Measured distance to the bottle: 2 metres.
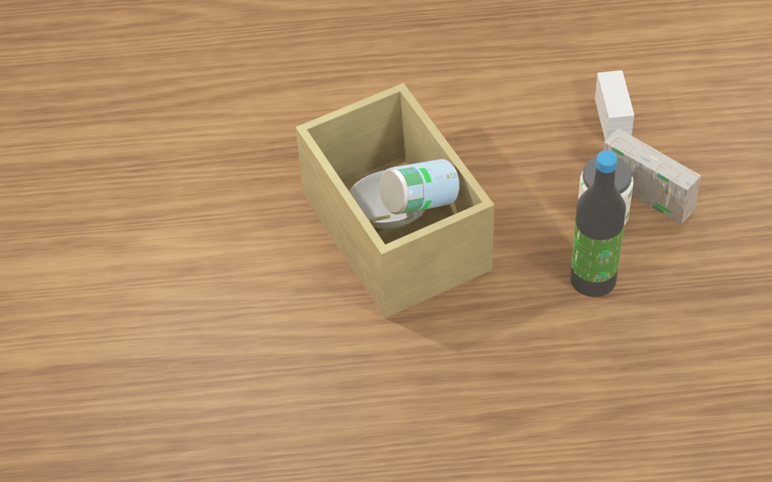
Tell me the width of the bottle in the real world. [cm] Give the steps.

Depth ≈ 200.0 cm, as given
Opposite edges: (575, 221), (623, 226)
Apparent size = √((623 − 575)² + (226 − 221)²) = 48 px
Focal length ≈ 1690 px
Physical size = depth × apparent size ÷ focal length = 200.0 × 48 ÷ 1690 = 5.7 cm
